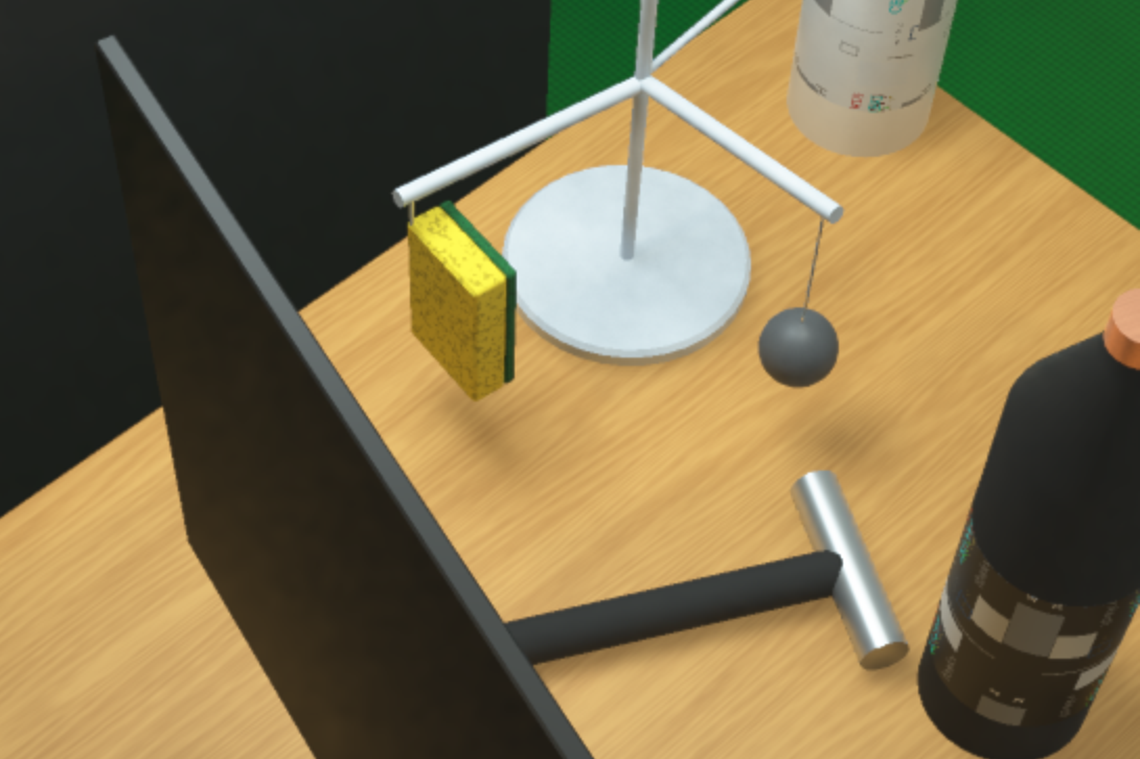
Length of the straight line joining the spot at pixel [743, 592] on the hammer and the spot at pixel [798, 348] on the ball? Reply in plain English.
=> Approximately 5.2 inches.
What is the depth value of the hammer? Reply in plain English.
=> About 47 inches from the camera.
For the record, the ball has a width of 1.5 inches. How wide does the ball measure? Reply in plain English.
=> 1.5 inches
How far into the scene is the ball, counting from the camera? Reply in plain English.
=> 43.2 inches from the camera.
